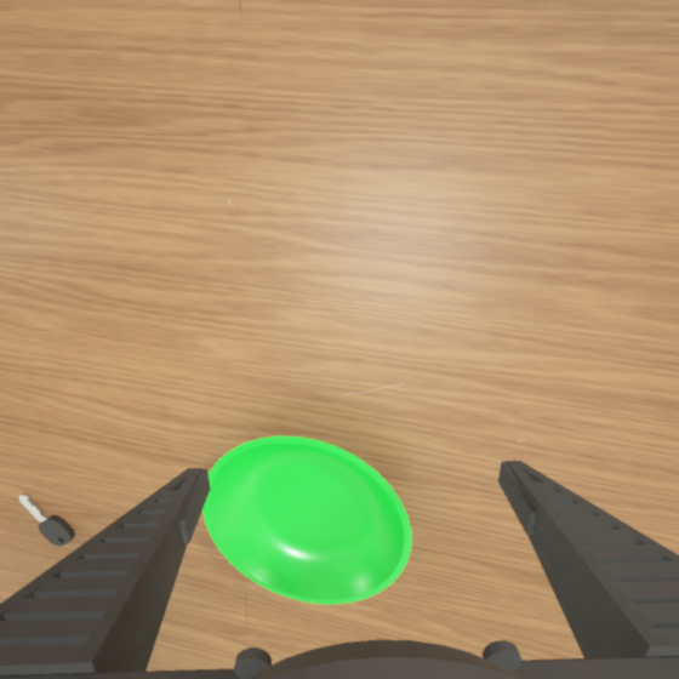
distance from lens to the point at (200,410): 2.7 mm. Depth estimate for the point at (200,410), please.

2.7 mm can't be right. It looks like about 187 mm.

